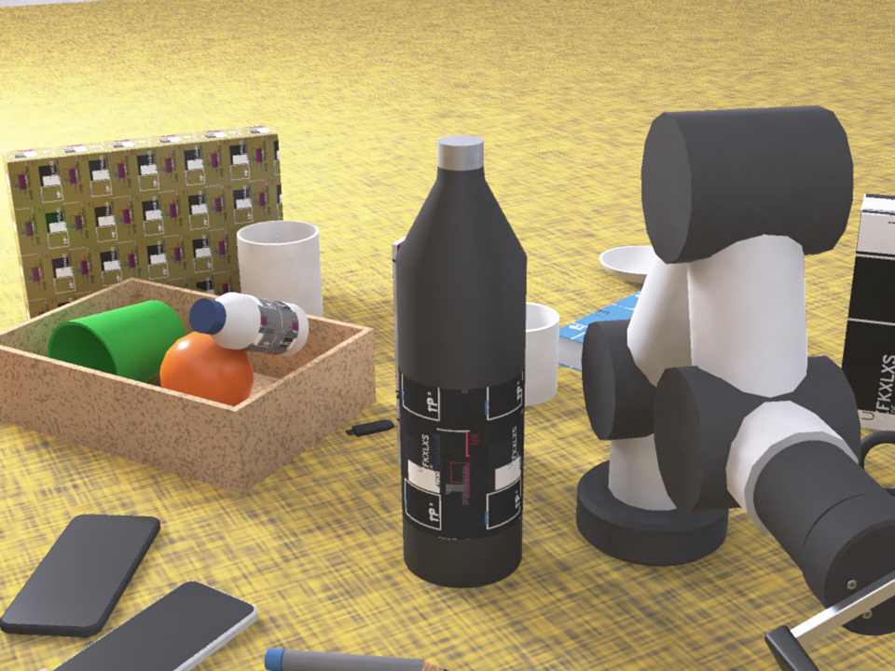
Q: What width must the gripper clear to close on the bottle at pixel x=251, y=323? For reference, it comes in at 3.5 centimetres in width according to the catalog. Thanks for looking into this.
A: 3.5 centimetres
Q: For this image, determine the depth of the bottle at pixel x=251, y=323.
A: 77.6 centimetres
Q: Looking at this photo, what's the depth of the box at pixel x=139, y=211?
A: 98.1 centimetres
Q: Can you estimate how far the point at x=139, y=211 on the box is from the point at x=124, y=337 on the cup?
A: 19.1 centimetres
